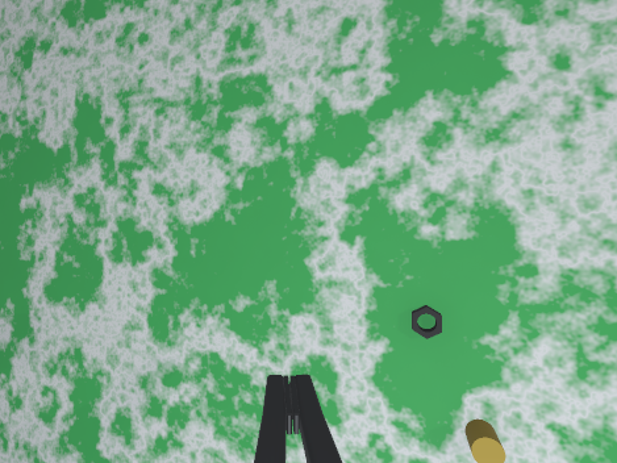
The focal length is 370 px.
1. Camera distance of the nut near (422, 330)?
0.276 metres.
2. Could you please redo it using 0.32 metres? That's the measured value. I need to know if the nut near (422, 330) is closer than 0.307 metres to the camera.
No.
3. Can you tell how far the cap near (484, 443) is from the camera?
0.291 metres.
